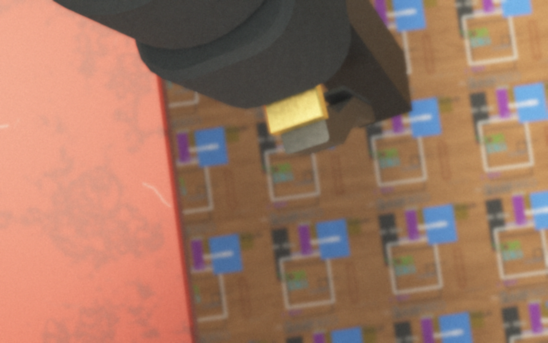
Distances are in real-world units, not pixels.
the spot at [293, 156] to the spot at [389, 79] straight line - 92 centimetres
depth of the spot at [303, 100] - 32 centimetres
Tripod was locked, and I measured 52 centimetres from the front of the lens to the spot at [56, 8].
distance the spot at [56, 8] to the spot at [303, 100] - 24 centimetres
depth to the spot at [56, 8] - 52 centimetres
